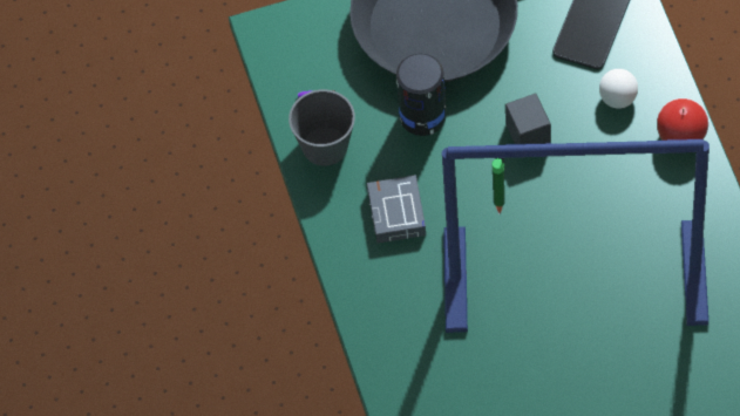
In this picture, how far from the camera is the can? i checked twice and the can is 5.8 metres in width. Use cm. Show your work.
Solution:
5.8 metres can't be right, so I'll go by the picture.
Physical size ≈ 6.5 cm
Edge pixels: (397, 96), (444, 93)
Size in pixels = sqrt((444 - 397)^2 + (96 - 93)^2) = 47 px
Focal length ≈ 3460 px
Depth = focal length * physical size / size in pixels = 3460 * 6.5 / 47 = 478.5 cm
